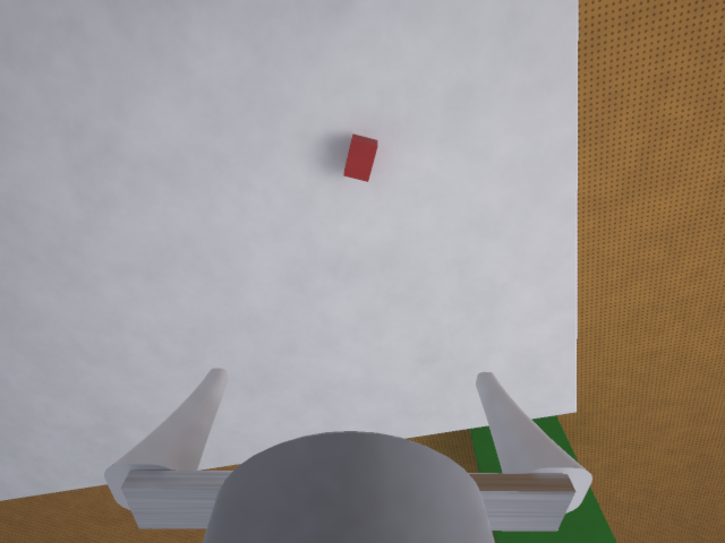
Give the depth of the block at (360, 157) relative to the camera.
About 39 centimeters
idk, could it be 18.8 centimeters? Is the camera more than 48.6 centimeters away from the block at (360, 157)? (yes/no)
No
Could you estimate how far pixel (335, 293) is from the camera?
About 50 centimeters
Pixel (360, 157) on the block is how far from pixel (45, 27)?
About 29.9 centimeters
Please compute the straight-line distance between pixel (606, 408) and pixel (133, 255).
About 160.3 centimeters
